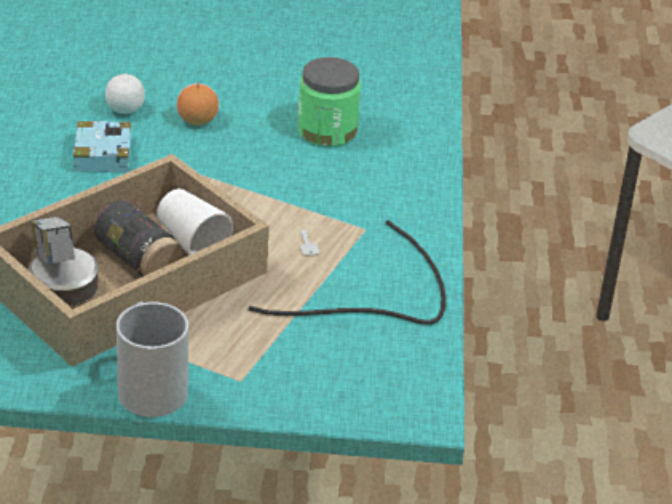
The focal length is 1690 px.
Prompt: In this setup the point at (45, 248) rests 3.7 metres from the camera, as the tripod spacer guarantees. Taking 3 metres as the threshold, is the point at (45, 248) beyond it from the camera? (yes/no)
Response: Yes

